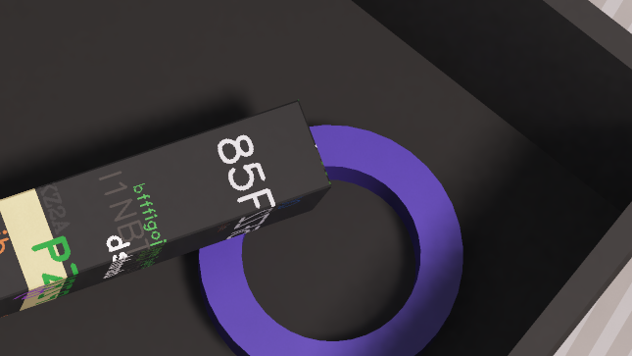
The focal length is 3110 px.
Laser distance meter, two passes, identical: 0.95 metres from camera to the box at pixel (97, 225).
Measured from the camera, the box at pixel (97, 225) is 0.95 metres away.
